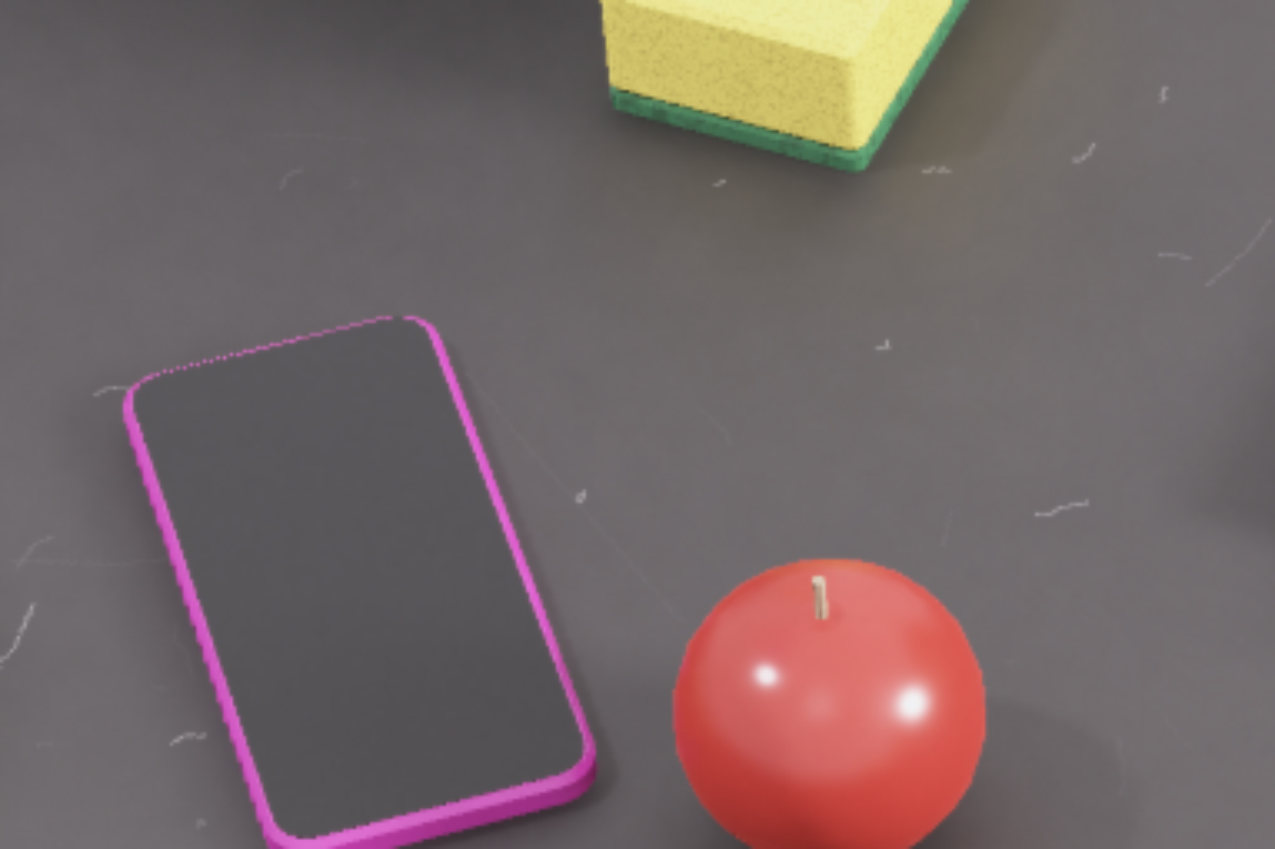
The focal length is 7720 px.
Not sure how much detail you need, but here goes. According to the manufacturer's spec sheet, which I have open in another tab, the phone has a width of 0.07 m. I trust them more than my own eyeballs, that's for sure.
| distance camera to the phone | 1.63 m |
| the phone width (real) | 0.07 m |
